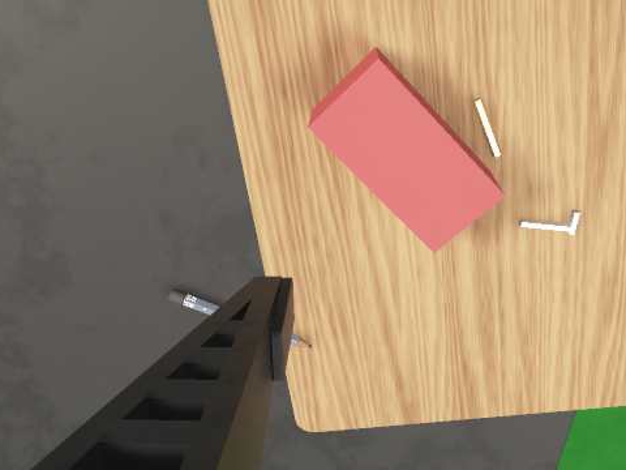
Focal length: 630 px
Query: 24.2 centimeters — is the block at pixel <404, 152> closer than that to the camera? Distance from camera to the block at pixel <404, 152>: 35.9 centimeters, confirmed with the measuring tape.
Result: No.
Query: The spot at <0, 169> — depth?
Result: About 43.2 centimeters.
